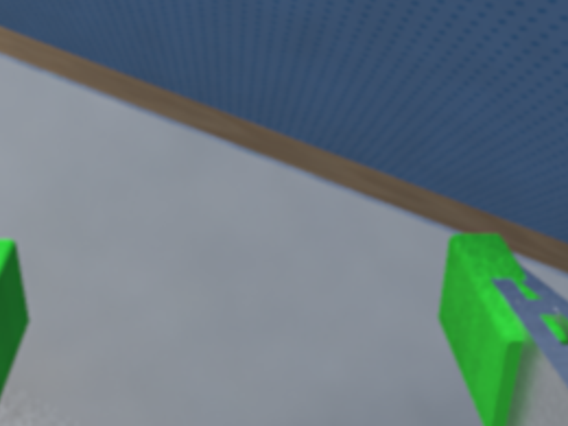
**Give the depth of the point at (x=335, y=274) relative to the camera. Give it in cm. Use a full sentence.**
The depth of the point at (x=335, y=274) is 22.9 cm.

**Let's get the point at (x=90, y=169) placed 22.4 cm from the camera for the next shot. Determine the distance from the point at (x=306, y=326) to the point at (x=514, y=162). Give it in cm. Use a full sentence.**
The direct distance between the point at (x=306, y=326) and the point at (x=514, y=162) works out to 66.5 cm.

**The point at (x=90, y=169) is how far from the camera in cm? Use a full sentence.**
In camera coordinates, the point at (x=90, y=169) has a depth of 22.7 cm.

